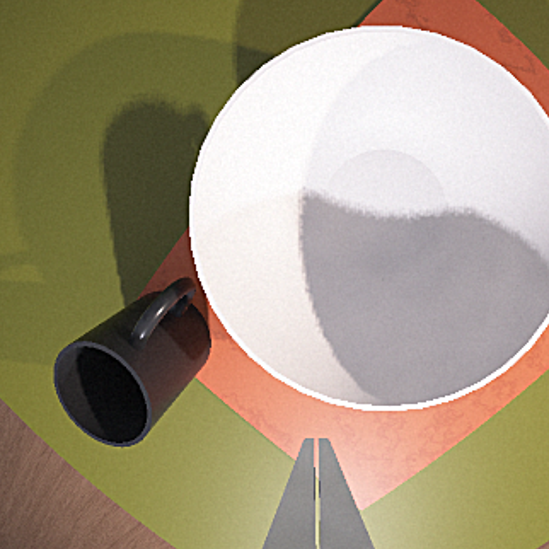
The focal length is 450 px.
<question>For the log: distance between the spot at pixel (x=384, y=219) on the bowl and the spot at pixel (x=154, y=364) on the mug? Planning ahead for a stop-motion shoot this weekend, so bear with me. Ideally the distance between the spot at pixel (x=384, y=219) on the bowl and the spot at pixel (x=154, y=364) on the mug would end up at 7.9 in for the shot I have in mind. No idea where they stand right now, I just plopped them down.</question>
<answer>6.3 in</answer>
